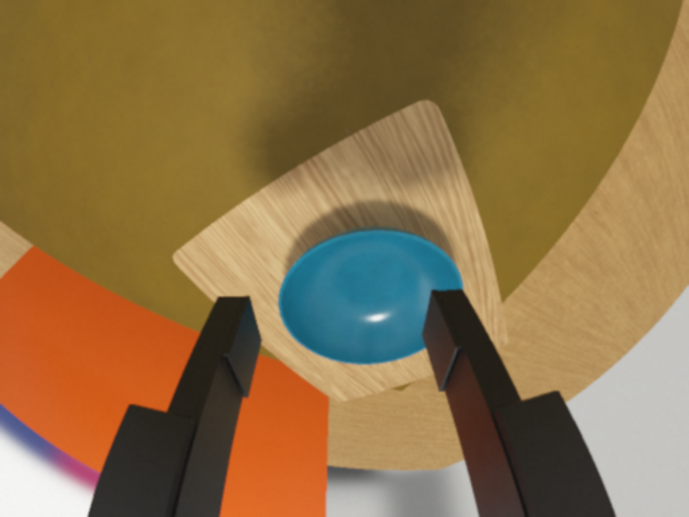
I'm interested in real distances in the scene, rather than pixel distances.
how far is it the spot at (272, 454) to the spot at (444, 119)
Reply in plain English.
That's roughly 67.9 centimeters.
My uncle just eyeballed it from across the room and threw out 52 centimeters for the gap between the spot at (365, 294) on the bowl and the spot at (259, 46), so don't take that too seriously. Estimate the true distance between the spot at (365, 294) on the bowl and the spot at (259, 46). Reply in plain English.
The distance is about 24.6 centimeters.
